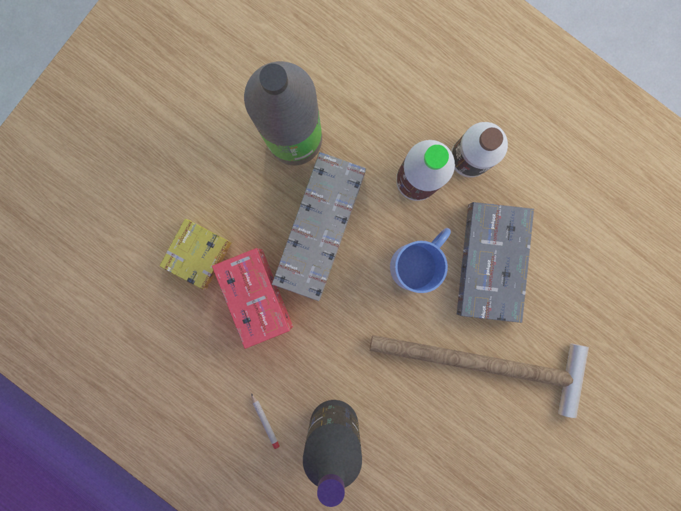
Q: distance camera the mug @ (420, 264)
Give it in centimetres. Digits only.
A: 97.5
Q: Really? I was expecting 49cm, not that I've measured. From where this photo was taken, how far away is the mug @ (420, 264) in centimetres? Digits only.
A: 97.5
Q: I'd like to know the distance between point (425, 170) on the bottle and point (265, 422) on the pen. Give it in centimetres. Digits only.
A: 46.3
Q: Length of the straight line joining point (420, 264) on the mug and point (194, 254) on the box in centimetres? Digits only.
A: 35.1
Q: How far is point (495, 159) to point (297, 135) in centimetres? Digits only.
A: 29
